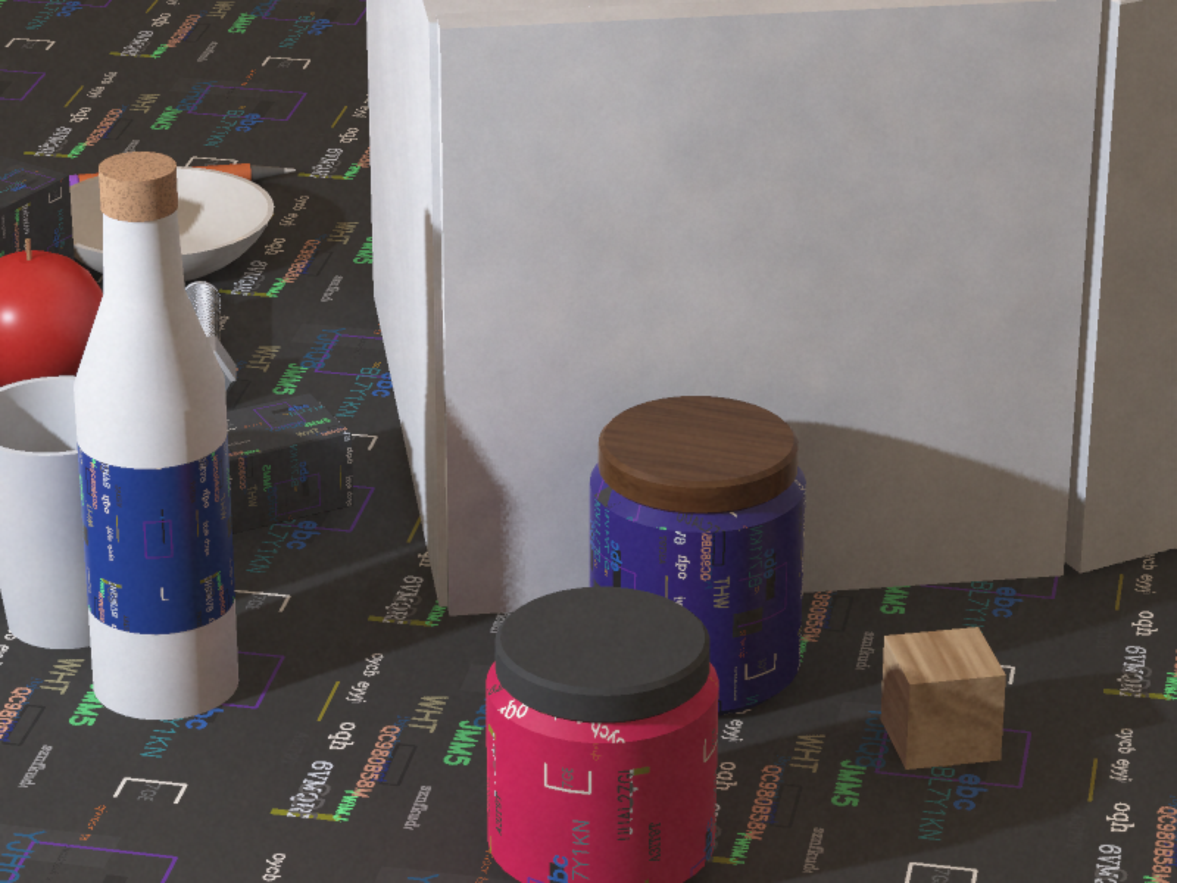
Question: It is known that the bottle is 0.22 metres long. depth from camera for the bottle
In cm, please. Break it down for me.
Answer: Actual size = 22.0 cm (as stated)
Opposite edges: (135, 152), (169, 719)
Size in pixels = √((169 − 135)² + (719 − 152)²) = 568 px
Focal length ≈ 3740 px
Depth = focal length × actual size / size in pixels = 3740 × 22.0 / 568 = 144.9 cm
